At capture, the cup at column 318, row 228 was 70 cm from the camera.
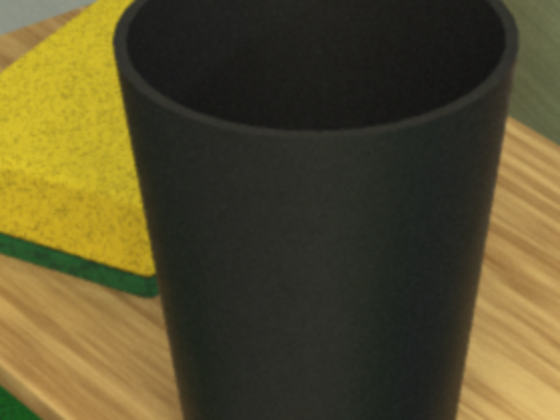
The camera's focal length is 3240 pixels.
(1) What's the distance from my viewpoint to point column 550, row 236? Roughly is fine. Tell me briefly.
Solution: 86 cm.
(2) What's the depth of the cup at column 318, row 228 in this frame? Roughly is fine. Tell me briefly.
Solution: 70 cm.
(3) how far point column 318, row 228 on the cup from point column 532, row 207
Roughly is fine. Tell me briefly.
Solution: 18 cm
